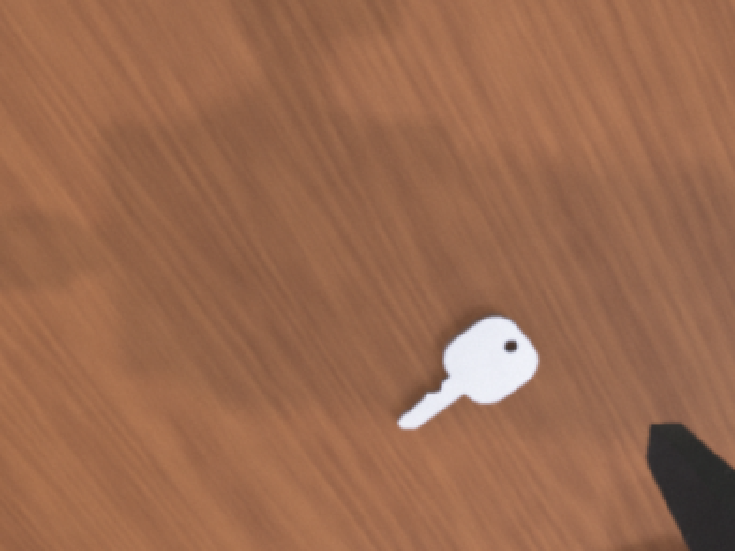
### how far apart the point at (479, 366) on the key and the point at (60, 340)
114 mm

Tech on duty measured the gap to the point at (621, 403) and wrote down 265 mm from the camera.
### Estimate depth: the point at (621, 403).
265 mm

